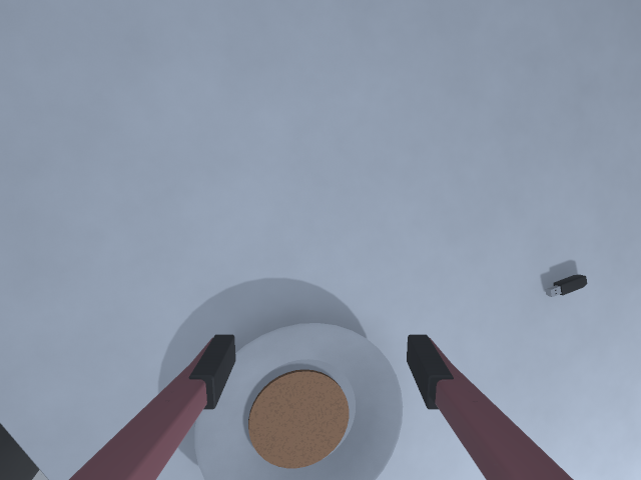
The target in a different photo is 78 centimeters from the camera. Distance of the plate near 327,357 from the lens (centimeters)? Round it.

32 centimeters

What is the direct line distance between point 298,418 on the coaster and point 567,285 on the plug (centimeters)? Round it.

30 centimeters

